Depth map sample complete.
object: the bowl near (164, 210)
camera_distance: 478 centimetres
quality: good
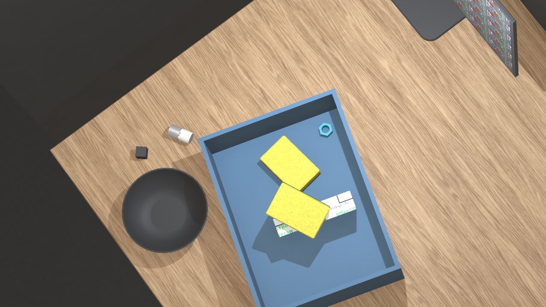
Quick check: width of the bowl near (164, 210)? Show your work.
Depth ≈ 478.0 cm (your figure)
Edges: (134, 241), (195, 179)
Size in the image = sqrt((195 - 134)^2 + (241 - 179)^2) = 87 px
Focal length ≈ 2120 px
True size = depth * size in the image / focal length = 478.0 * 87 / 2120 = 19.6 cm
